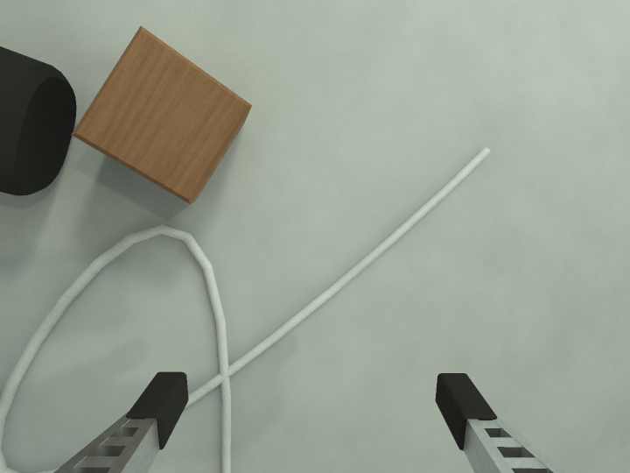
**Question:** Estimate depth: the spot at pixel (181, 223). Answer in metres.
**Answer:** The depth is 0.154 m.

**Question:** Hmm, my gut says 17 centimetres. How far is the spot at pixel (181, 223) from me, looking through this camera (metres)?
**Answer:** Estimated at 0.154 m.

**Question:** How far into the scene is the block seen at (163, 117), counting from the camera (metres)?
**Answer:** It's roughly 0.111 m from the lens.

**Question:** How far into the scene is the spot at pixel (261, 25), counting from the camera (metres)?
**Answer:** Roughly 0.151 m from the viewpoint.

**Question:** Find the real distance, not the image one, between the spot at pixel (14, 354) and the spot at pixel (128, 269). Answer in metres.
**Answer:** It's about 0.055 m.

